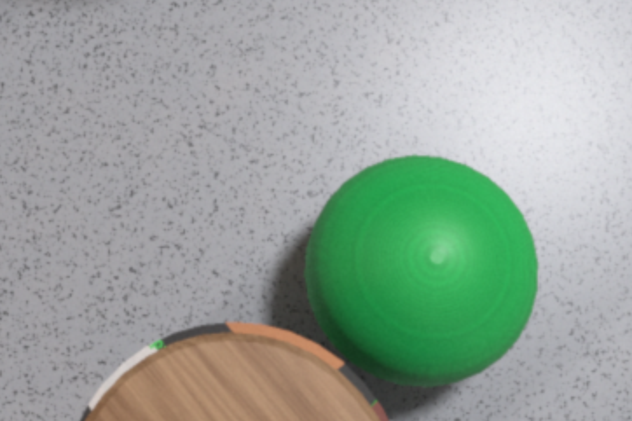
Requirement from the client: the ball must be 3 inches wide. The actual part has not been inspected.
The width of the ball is 2.5 inches.
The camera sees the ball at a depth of 12.3 inches.
